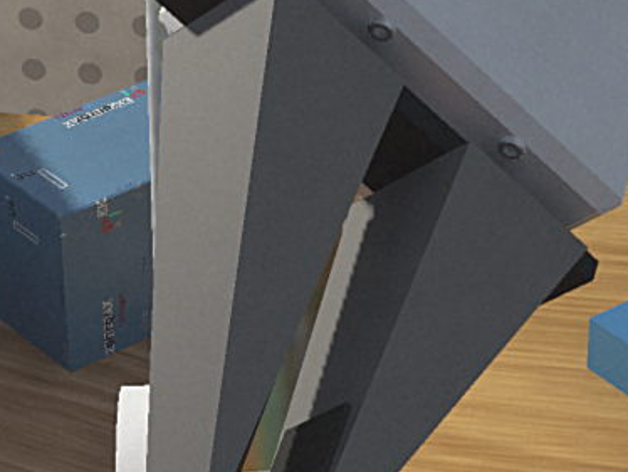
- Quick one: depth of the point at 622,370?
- 1028 mm
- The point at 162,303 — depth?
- 485 mm
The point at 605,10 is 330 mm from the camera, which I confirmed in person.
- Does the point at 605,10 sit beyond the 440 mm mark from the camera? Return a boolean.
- False
